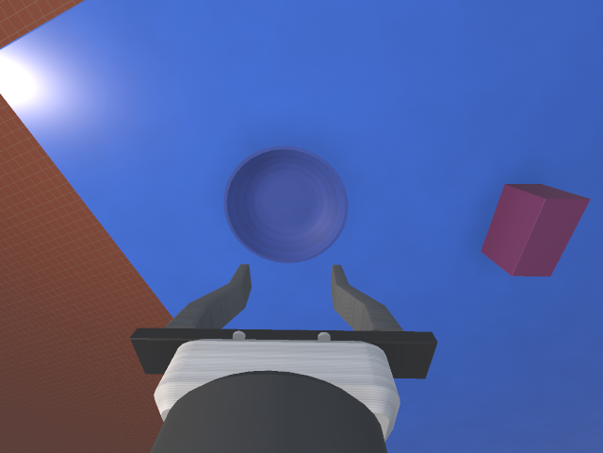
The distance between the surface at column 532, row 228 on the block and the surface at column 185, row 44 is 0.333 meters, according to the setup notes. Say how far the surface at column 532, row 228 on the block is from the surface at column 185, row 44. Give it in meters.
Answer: 0.333
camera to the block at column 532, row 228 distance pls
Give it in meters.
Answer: 0.212
